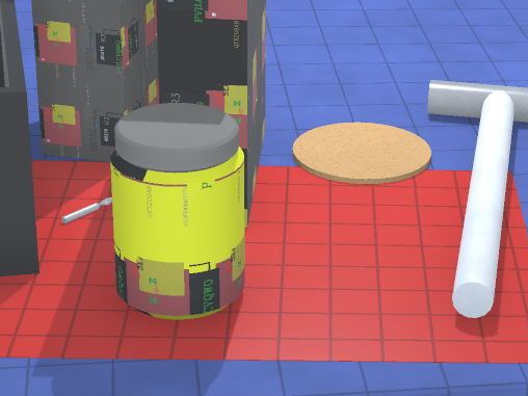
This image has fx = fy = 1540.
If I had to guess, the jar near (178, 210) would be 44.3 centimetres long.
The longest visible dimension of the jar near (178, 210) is 12.6 centimetres.
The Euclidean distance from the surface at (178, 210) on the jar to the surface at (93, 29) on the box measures 23.9 centimetres.
